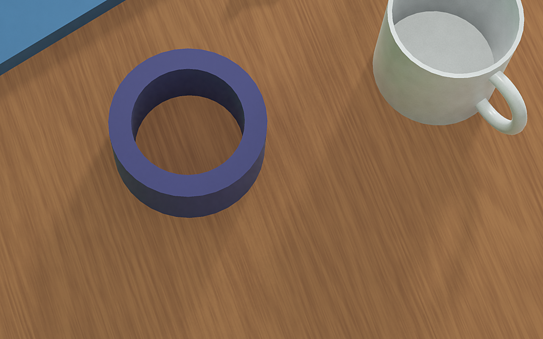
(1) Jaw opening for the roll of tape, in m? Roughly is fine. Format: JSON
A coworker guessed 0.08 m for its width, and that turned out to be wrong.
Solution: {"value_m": 0.1}
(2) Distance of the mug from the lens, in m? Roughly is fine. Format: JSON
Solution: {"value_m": 0.95}
